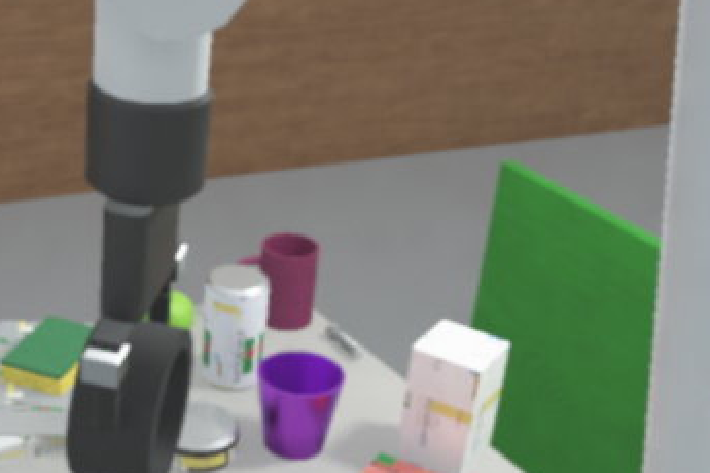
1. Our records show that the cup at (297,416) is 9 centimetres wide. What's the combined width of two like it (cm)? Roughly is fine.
18
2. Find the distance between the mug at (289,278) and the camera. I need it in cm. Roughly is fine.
181
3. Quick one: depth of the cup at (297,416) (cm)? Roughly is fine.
155
